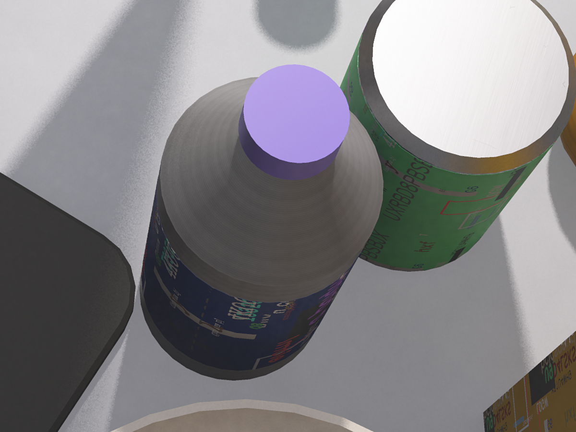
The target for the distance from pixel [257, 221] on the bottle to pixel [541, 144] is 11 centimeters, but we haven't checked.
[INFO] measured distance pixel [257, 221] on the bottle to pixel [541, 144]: 10.8 centimeters
